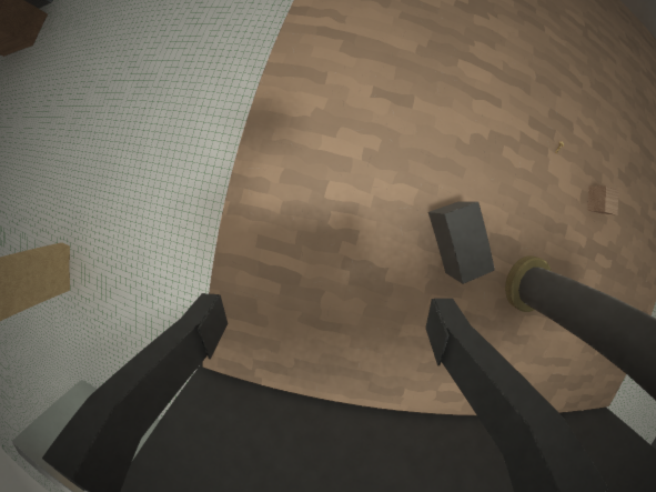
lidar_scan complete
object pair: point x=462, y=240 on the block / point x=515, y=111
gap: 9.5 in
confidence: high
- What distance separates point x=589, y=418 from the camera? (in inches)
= 16.2
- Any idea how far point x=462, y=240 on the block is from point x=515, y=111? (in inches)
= 9.5
